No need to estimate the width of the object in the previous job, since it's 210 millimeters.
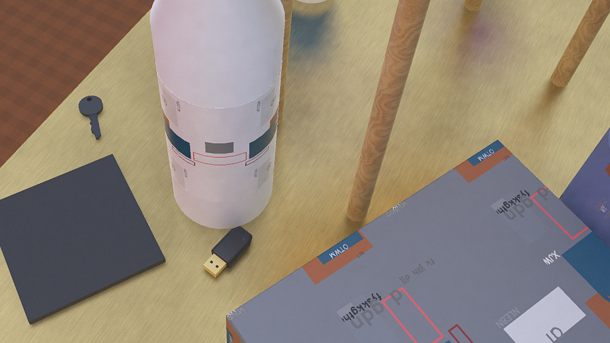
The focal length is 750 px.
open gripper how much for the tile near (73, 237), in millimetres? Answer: 100 mm
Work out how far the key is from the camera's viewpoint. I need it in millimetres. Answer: 604 mm
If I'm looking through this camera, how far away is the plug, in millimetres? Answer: 532 mm
